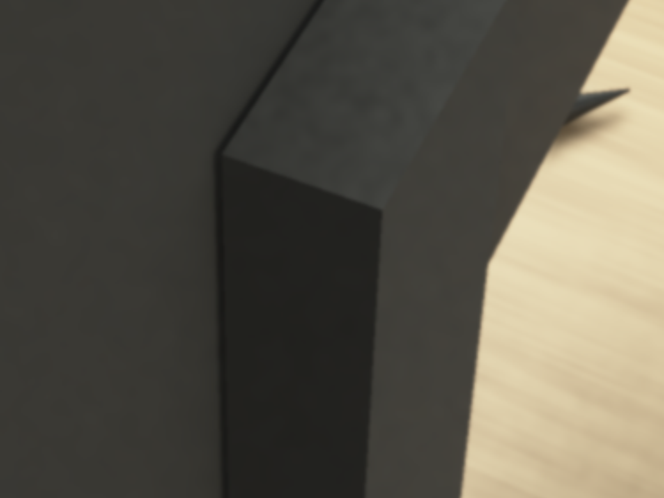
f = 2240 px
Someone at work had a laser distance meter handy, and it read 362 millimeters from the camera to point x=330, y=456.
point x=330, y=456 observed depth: 362 millimeters
